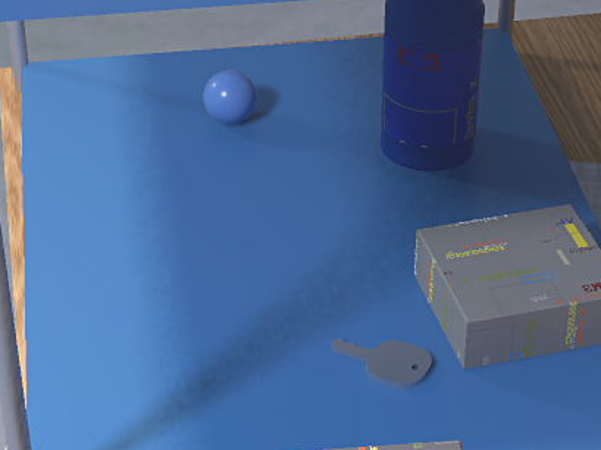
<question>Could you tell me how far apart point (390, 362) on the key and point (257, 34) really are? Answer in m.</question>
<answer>1.991</answer>
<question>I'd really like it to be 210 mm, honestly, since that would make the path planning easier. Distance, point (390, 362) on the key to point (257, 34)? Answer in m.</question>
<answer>1.991</answer>
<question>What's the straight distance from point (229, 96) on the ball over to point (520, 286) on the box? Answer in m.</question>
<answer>0.222</answer>
